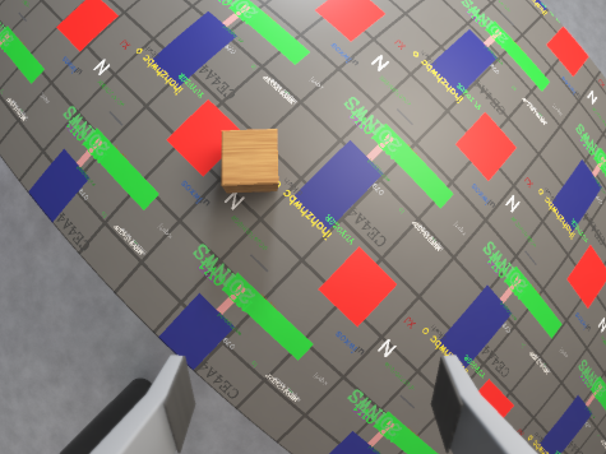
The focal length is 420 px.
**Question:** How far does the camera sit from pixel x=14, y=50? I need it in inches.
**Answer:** 14.7in

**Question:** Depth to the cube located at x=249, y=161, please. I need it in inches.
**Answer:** 13.4in

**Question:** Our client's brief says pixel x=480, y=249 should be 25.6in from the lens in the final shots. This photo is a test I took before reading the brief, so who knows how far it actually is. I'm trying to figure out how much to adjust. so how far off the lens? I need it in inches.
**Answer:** 15.9in

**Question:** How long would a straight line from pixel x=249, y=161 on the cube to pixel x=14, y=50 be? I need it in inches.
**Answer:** 12.8in

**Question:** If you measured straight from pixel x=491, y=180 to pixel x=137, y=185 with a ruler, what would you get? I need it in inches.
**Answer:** 14in

